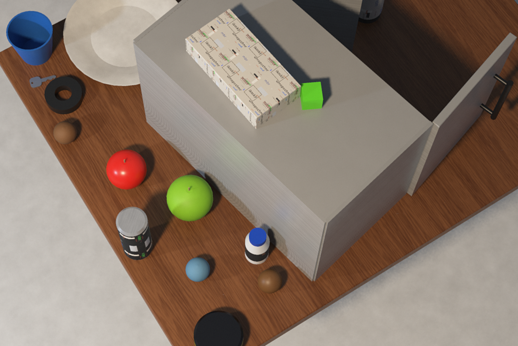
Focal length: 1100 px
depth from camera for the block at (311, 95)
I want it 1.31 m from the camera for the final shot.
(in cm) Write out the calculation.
True size ≈ 3.4 cm
Edge pixels: (300, 96), (322, 94)
Size in the image = √((322 - 300)² + (96 - 94)²) = 22 px
Depth = focal length · true size / size in the image = 1100 · 3.4 / 22 = 170.0 cm
